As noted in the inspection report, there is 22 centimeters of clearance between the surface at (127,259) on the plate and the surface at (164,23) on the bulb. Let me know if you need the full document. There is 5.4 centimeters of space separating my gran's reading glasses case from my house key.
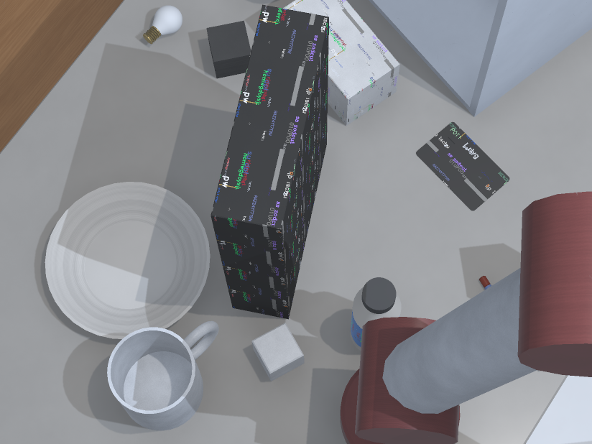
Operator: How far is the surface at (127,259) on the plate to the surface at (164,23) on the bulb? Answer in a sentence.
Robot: I get 22 centimeters.
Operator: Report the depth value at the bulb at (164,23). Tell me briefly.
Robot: Depth: 117.4 centimeters.
